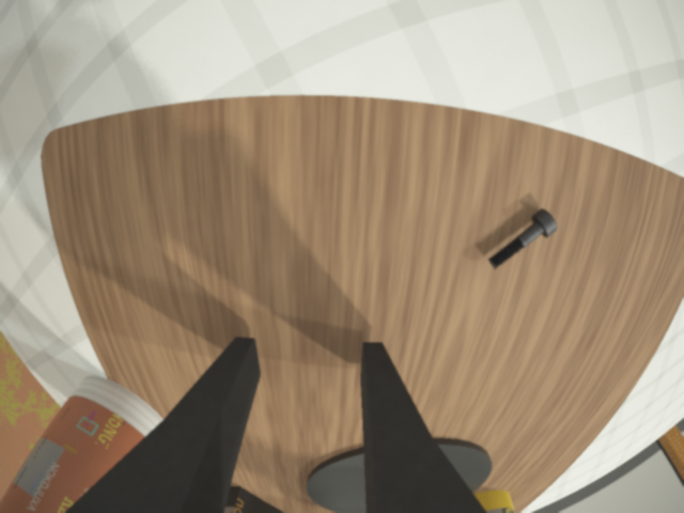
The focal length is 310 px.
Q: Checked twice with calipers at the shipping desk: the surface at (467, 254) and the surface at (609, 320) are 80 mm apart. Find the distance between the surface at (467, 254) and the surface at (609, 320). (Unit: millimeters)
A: 80 mm
